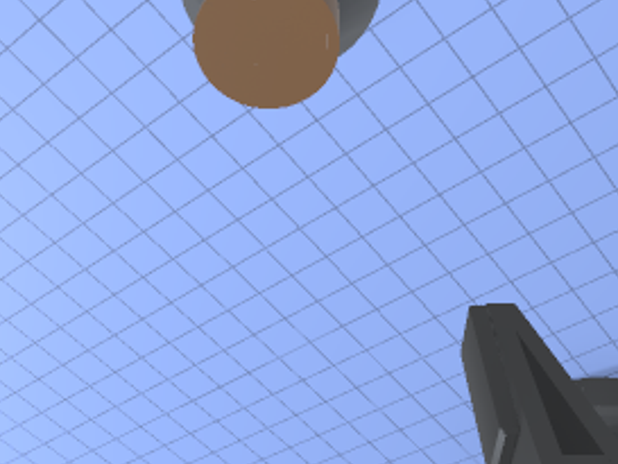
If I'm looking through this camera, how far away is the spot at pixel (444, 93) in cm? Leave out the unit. 29
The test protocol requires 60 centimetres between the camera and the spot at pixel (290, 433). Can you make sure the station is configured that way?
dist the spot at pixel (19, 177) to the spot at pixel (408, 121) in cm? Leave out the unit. 16.9
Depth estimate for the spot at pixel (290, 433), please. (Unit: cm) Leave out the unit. 42.2
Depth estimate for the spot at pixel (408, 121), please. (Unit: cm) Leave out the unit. 29.8
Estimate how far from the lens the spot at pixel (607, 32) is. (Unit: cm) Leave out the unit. 27.2
